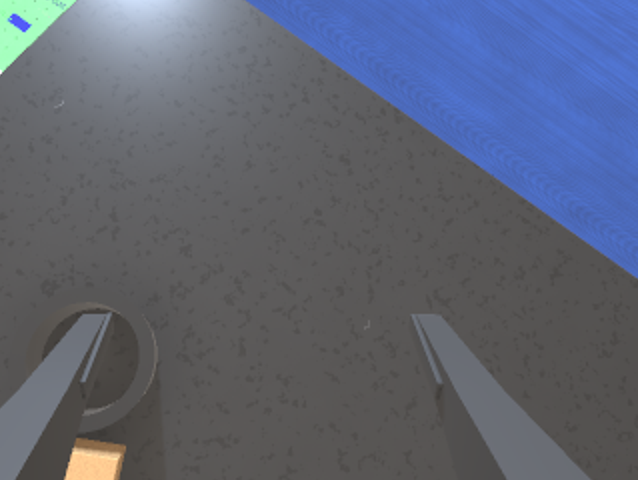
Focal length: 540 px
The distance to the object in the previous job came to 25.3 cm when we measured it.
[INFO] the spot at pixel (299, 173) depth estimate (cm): 48.3
